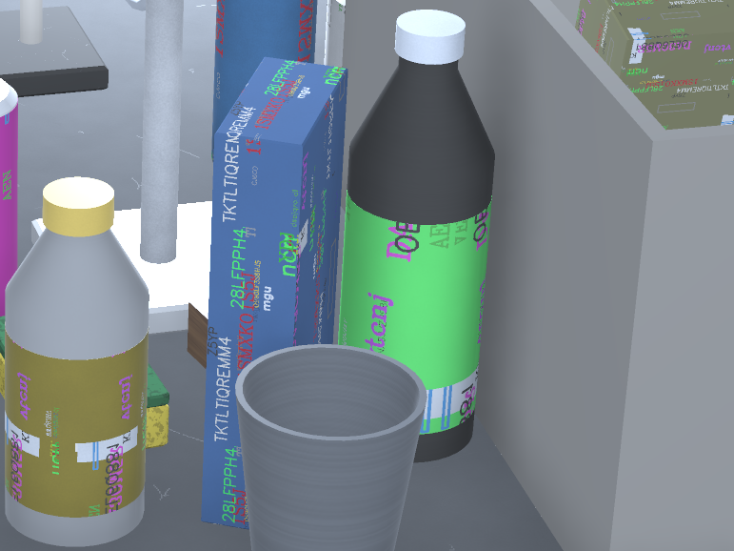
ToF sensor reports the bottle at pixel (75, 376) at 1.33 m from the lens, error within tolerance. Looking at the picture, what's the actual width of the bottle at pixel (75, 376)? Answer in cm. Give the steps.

Depth ≈ 133.0 cm (from the question)
Opposite edges: (5, 362), (147, 362)
Apparent span = 147 - 5 = 142 px
Focal length ≈ 3120 px
Real span = depth * apparent span / focal length = 133.0 * 142 / 3120 = 6.1 cm
